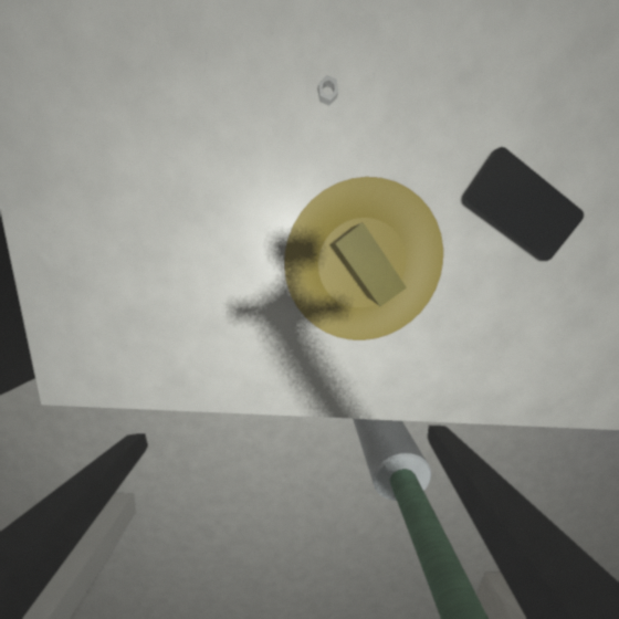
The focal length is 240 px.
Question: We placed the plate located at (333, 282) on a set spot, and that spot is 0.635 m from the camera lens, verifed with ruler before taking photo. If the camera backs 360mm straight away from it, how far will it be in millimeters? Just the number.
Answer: 995

